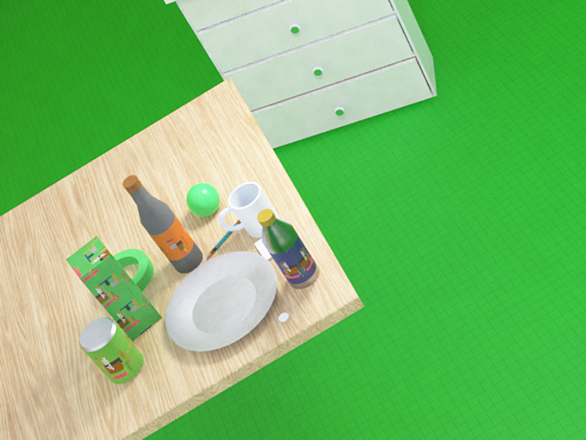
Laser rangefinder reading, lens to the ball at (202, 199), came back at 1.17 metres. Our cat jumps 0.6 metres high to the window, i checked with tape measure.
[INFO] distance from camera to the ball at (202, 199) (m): 1.17
